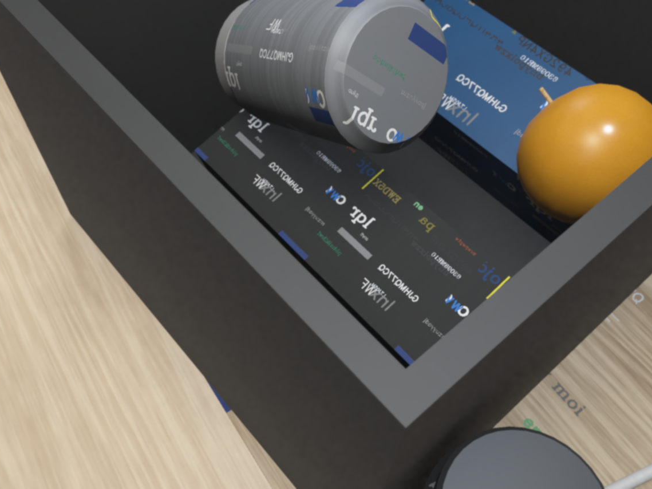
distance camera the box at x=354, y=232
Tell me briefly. 38.1 cm from the camera.
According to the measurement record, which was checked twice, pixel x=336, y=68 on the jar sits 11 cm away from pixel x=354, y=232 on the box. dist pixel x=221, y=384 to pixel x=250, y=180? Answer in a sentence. It comes to 11.7 cm.
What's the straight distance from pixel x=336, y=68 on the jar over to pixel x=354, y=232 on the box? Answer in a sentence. No need to estimate: it's 11 cm.
